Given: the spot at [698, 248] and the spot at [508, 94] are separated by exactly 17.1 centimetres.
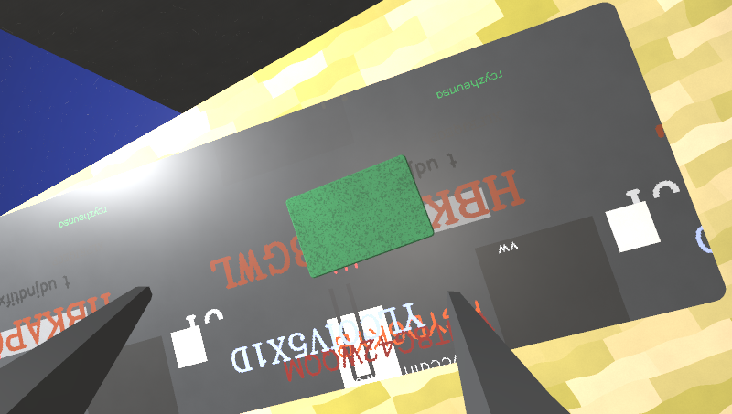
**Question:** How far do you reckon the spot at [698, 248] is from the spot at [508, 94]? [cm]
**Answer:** 17.1 centimetres.

